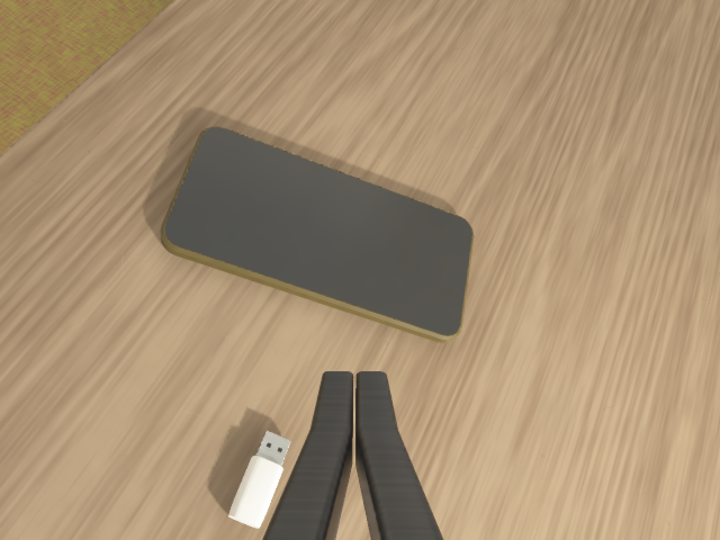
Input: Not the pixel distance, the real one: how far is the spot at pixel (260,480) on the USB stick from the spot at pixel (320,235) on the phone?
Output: 124 millimetres
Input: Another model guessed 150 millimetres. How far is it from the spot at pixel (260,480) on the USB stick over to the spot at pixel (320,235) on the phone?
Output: 124 millimetres
